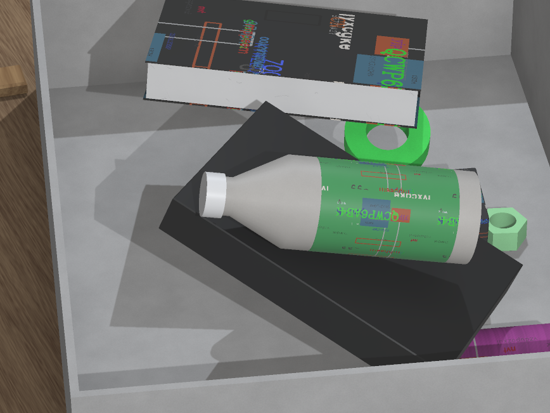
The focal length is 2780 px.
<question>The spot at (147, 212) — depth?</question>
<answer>Around 2.14 metres.</answer>
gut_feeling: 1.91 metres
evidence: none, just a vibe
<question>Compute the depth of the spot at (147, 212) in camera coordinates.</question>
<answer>Looks like 2.14 metres.</answer>
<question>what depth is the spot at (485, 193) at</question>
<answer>I'd estimate 2.16 metres.</answer>
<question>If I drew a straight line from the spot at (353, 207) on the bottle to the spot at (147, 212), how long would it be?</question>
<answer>~0.34 metres</answer>
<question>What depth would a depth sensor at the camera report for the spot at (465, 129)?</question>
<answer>Roughly 2.23 metres from the viewpoint.</answer>
